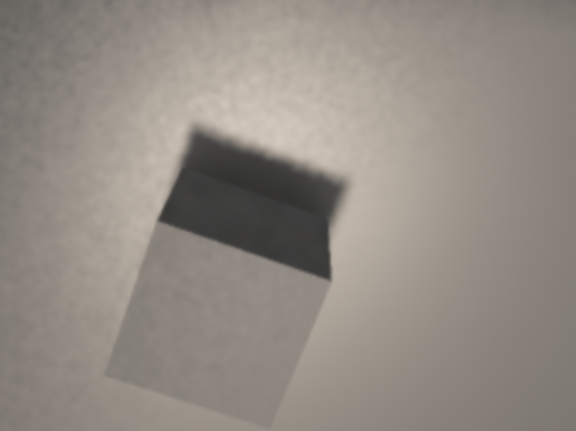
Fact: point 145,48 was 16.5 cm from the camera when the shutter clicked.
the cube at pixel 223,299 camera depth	14.8 cm
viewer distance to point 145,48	16.5 cm
